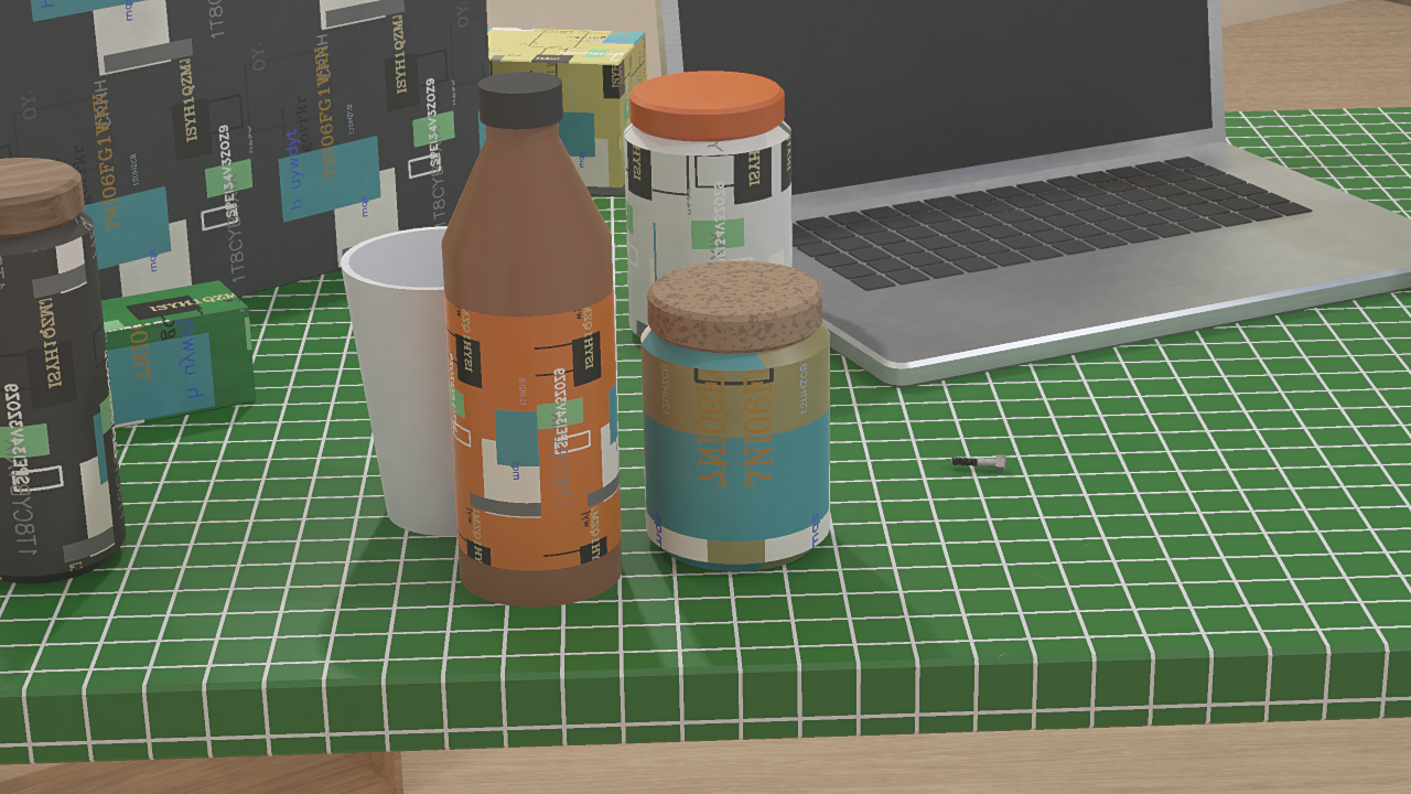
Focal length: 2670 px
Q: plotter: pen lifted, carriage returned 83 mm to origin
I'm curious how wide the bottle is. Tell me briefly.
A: About 61 mm.
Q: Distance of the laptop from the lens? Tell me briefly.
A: About 1451 mm.
